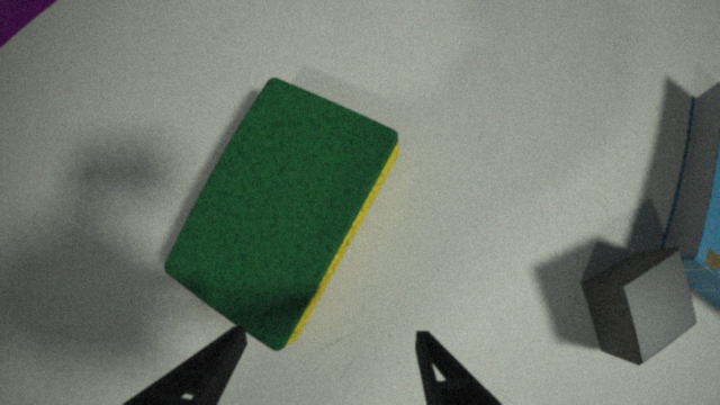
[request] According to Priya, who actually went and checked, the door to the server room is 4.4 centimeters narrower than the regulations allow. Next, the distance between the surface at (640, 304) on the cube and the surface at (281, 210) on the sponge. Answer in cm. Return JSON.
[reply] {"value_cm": 15.7}
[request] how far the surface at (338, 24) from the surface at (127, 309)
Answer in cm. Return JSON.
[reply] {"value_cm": 21}
